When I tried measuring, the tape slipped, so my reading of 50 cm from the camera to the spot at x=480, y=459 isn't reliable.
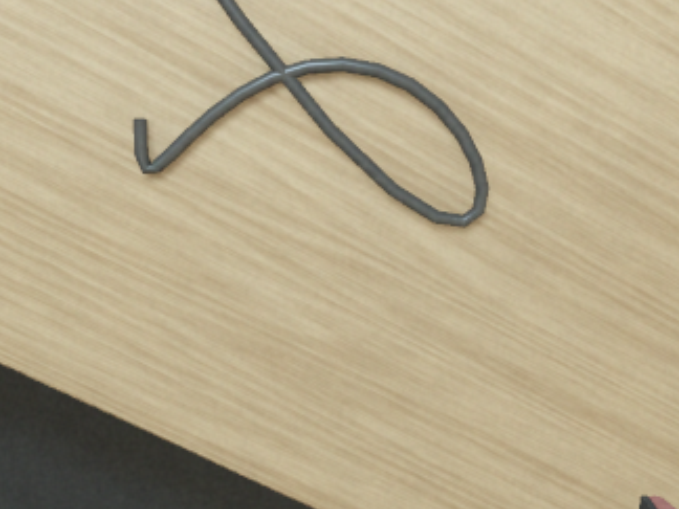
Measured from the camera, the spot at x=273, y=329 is 33.1 cm away.
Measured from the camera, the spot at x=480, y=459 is 35 cm away.
